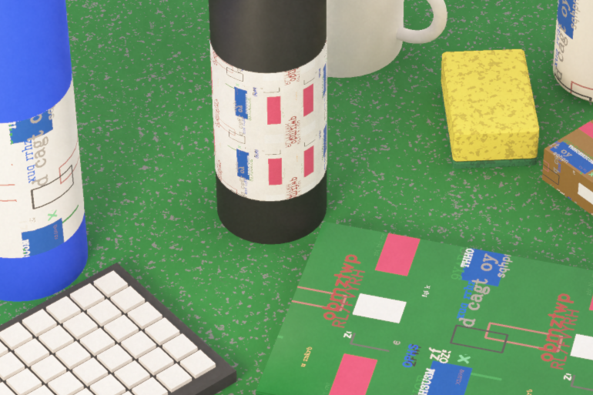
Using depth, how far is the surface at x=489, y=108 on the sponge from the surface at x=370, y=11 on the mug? About 12 centimeters
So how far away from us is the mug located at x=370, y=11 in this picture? About 177 centimeters
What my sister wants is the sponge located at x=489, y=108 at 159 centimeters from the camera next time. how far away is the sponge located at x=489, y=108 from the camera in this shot About 173 centimeters
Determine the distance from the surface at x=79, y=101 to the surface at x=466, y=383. About 40 centimeters
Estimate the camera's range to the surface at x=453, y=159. About 173 centimeters
